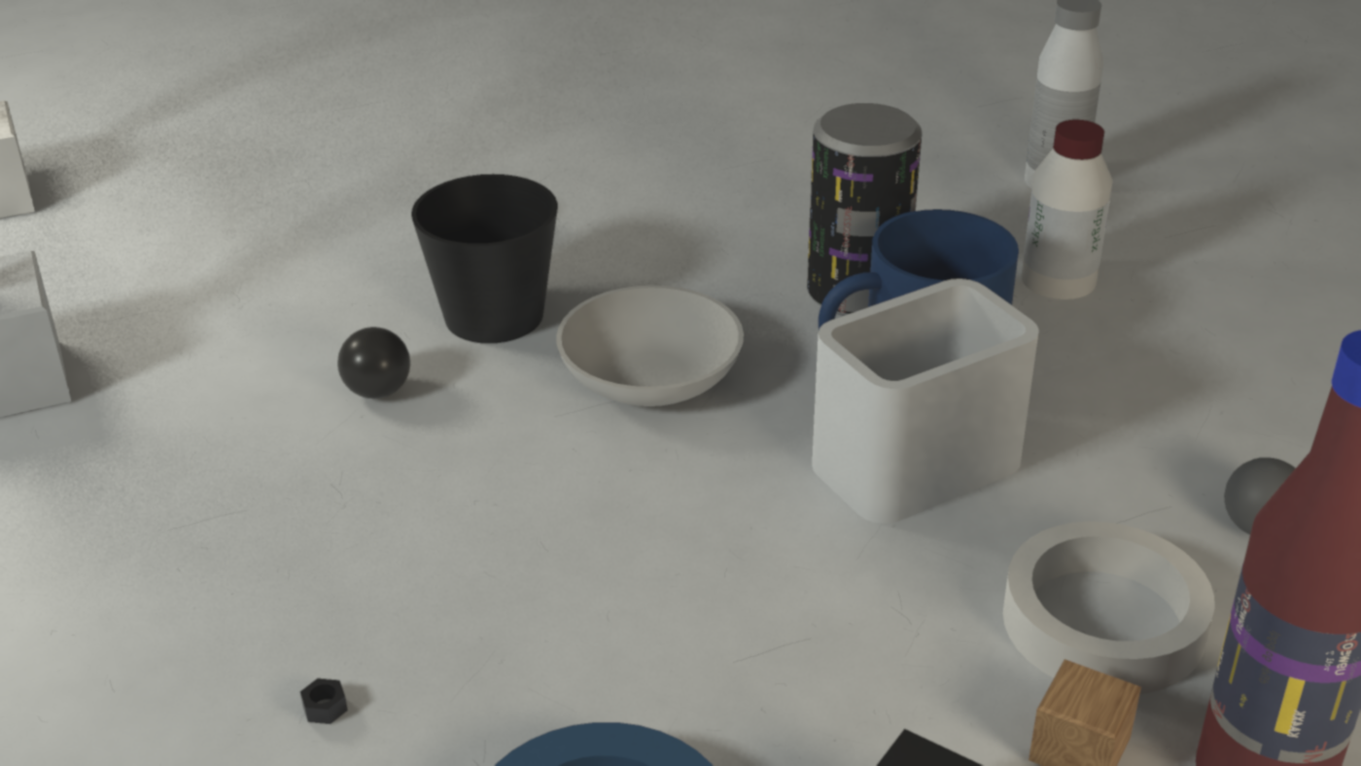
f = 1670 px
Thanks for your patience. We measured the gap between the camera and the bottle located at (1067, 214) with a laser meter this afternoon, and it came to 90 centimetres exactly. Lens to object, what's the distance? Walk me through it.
Distance from the camera = 90.0 cm, as given
Answer: 90.0 cm
